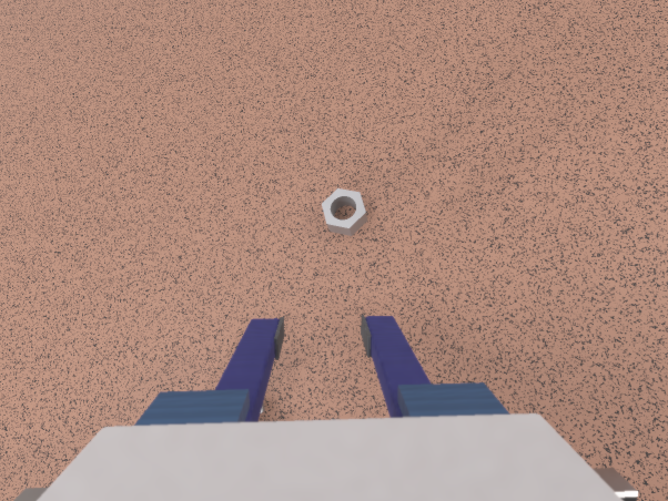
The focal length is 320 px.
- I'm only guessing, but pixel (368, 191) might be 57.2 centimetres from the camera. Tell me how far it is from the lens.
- Maybe 22.2 centimetres.
